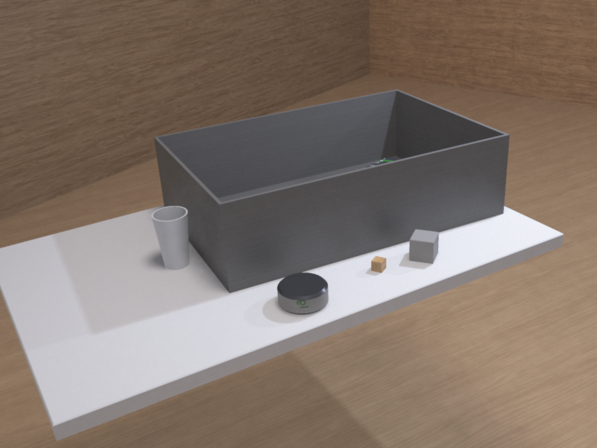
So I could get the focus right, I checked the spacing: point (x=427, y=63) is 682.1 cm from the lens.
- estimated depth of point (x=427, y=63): 682.1 cm
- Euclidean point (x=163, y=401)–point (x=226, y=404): 26 cm
